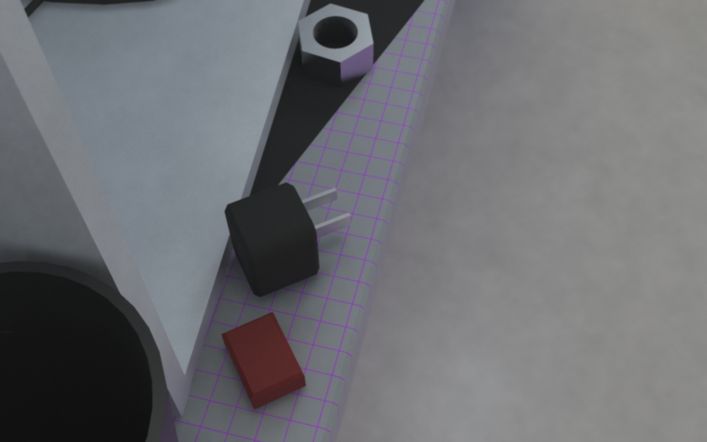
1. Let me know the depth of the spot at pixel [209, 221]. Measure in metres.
Roughly 0.345 m
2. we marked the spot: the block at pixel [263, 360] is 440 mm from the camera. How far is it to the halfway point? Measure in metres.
0.22 m
